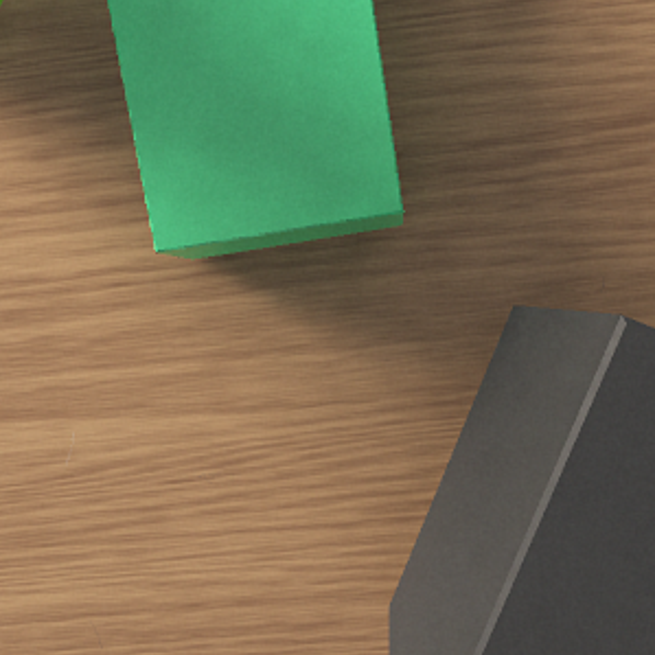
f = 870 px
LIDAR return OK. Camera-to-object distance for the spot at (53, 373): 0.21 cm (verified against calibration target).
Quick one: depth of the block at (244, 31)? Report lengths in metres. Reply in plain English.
Looks like 0.171 meters.
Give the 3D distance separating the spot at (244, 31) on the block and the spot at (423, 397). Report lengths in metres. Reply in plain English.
Around 0.087 meters, point to point.
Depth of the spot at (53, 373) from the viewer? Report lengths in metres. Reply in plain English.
Roughly 0.21 meters. The 0.21 cm figure must have the wrong number or unit.
